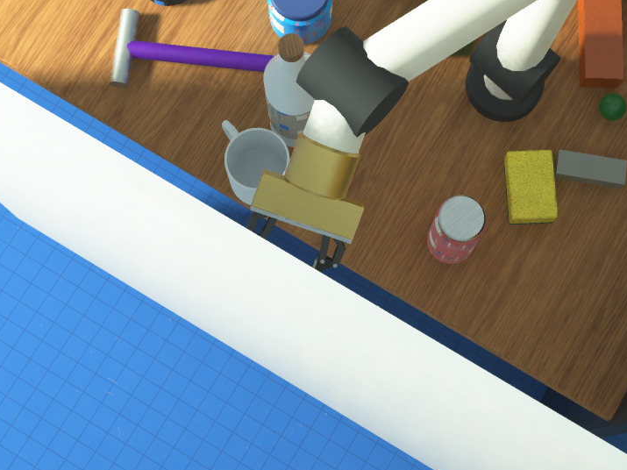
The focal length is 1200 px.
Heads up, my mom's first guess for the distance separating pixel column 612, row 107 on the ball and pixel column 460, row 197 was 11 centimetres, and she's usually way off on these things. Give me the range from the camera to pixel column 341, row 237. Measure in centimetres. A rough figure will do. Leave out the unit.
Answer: 133
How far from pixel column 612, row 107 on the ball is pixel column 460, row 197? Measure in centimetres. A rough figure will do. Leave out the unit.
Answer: 30
